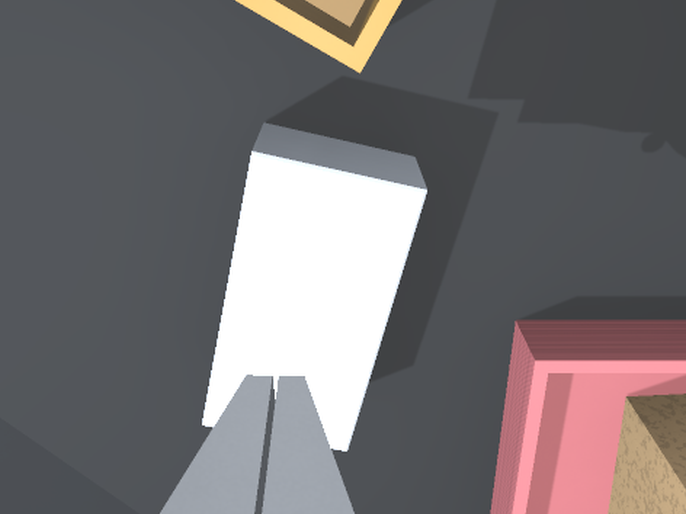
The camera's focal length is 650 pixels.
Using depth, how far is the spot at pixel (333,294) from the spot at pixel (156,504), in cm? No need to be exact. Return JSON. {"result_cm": 13}
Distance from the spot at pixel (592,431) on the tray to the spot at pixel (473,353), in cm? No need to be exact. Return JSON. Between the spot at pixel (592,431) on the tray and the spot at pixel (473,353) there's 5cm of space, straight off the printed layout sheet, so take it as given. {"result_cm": 5}
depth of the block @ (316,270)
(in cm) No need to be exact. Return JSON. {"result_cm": 16}
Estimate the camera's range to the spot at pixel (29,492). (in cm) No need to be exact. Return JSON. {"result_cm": 23}
